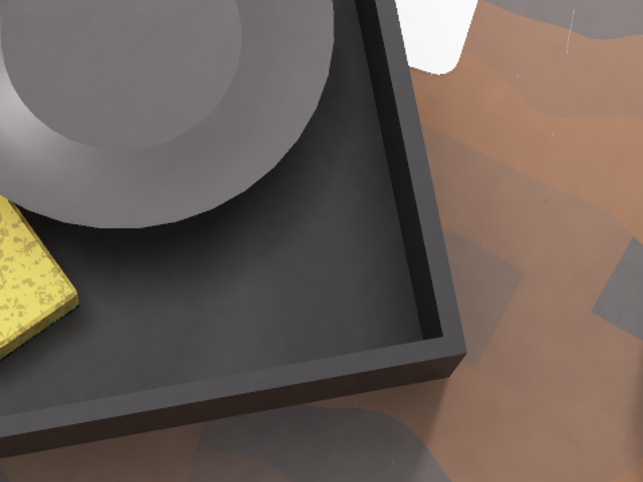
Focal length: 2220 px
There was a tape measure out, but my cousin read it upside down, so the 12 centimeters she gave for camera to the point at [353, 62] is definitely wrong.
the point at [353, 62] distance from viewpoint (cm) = 110.9
